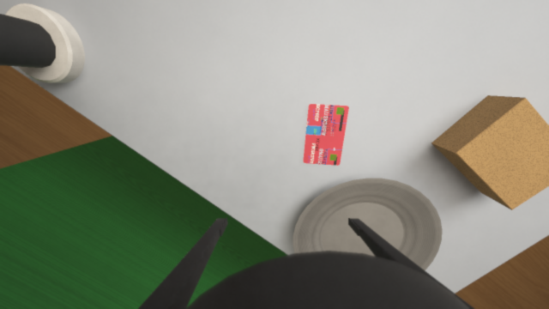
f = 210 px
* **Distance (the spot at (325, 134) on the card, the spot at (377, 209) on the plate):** 15 cm.
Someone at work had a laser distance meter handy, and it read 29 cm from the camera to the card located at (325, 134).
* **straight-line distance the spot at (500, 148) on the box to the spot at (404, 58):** 15 cm.
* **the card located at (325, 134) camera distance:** 29 cm.
